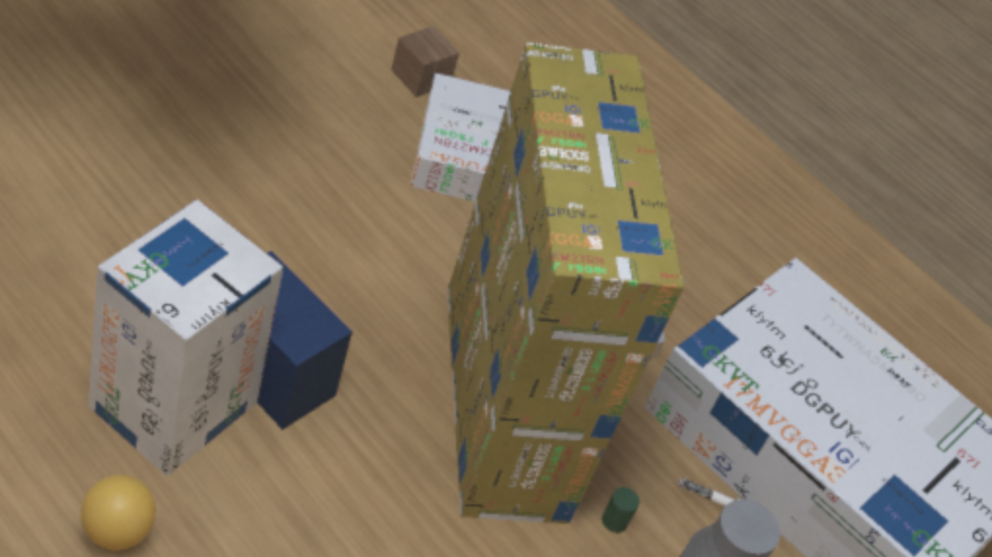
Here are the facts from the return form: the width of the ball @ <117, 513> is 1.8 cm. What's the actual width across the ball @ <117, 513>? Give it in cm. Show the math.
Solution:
Real size ≈ 1.8 cm, as given
Answer: 1.8 cm
